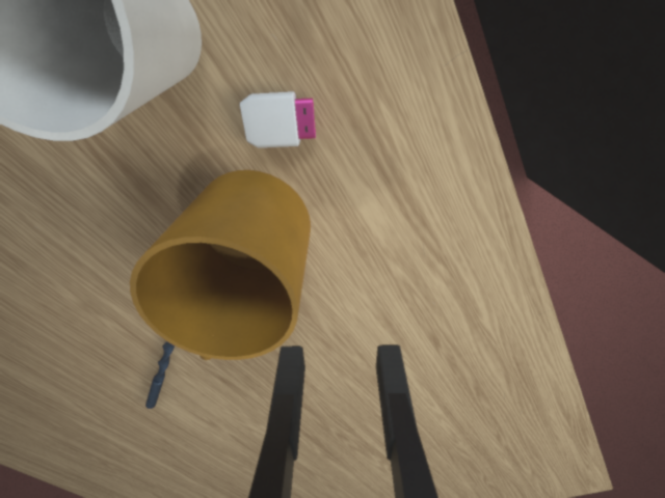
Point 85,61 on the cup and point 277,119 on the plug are 95 millimetres apart.
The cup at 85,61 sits 153 millimetres from the camera.
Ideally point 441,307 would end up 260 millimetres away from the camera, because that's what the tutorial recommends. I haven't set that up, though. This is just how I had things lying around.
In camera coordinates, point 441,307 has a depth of 279 millimetres.
